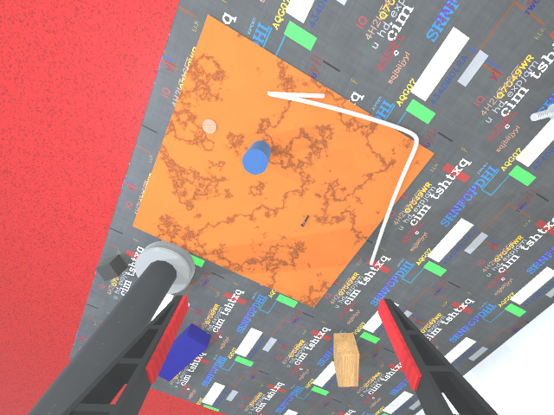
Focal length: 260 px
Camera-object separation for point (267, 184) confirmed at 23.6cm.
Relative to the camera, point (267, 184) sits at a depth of 23.6cm.
